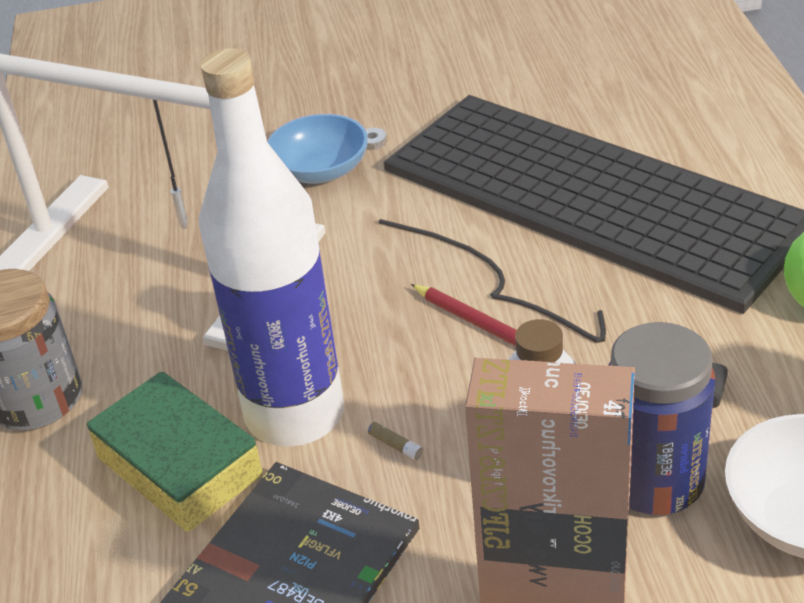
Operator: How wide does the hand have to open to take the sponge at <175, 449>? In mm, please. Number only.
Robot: 78
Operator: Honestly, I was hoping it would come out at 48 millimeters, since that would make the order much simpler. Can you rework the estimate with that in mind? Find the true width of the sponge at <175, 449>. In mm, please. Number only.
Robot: 78
